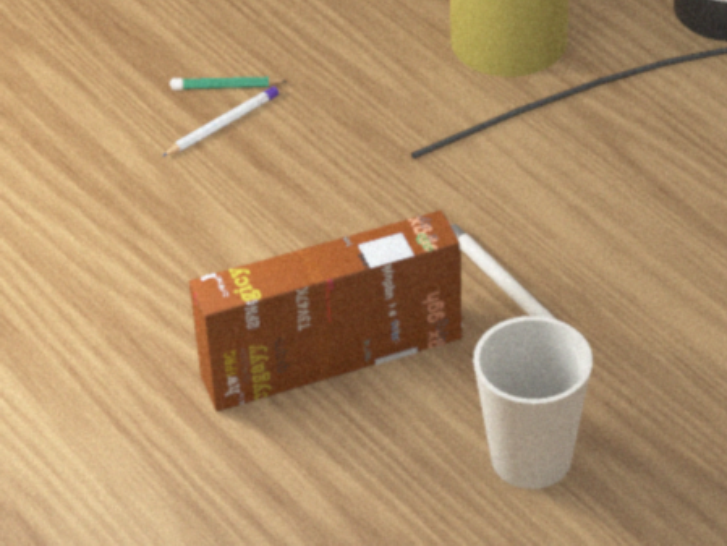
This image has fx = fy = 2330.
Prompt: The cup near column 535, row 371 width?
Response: 0.06 m

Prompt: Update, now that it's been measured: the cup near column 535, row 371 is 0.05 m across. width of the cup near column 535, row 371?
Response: 0.05 m

